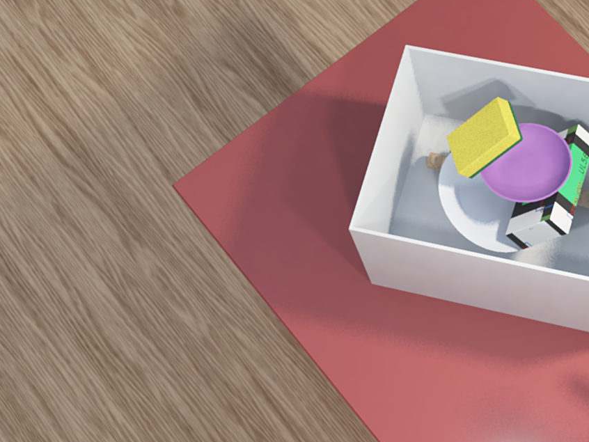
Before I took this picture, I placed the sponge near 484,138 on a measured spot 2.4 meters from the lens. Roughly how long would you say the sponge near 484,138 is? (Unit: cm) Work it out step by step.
Distance from the camera = 240.0 cm (as stated)
Edges: (454, 160), (514, 115)
Size in pixels = √((514 - 454)² + (160 - 115)²) = 75 px
Focal length ≈ 1650 px
Real size = distance from the camera × size in pixels / focal length = 240.0 × 75 / 1650 = 10.9 cm
